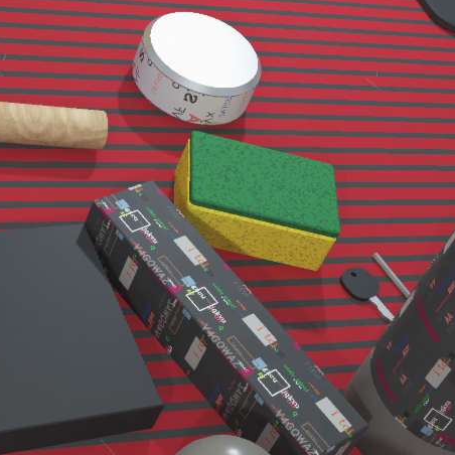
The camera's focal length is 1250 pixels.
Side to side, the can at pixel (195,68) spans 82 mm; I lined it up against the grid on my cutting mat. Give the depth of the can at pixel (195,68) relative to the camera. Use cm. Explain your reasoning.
Real size = 8.2 cm (your figure)
Edge pixels: (139, 46), (253, 92)
Size in the image = √((253 − 139)² + (92 − 46)²) = 123 px
Depth = focal length × real size / size in the image = 1250 × 8.2 / 123 = 83.3 cm
